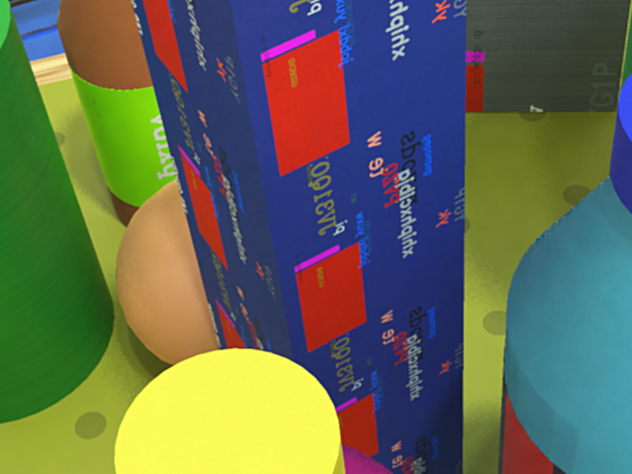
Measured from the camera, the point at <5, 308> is 31 cm away.
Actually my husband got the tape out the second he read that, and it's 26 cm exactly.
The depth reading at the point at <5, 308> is 26 cm.
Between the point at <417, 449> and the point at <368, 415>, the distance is 2.4 cm.
